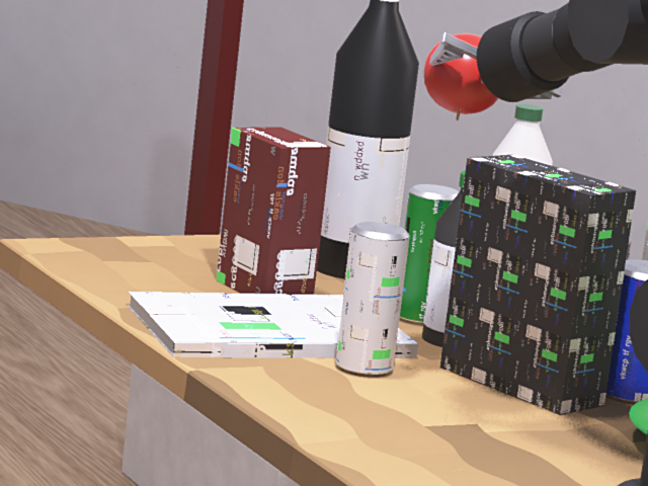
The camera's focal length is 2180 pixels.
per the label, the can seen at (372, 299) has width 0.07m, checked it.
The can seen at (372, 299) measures 0.07m across.
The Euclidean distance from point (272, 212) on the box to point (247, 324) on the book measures 0.21m.
